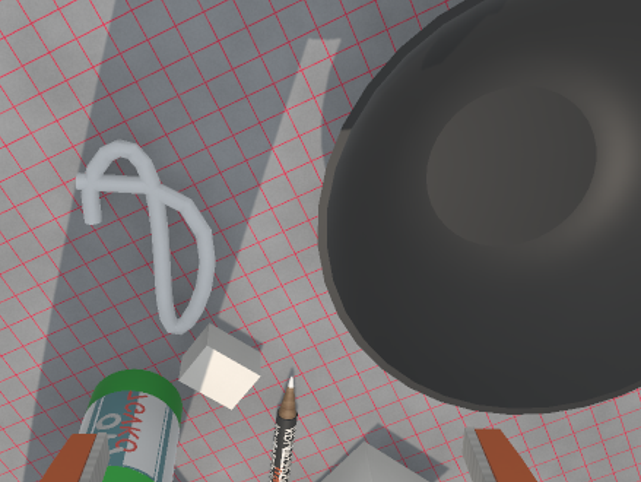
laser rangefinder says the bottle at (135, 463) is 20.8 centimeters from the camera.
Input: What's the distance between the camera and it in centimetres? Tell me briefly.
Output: 20.8 centimeters.
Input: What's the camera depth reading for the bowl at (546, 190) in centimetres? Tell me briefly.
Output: 22.6 centimeters.
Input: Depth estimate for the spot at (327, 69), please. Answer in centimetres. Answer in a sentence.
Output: The depth is 20.4 centimeters.
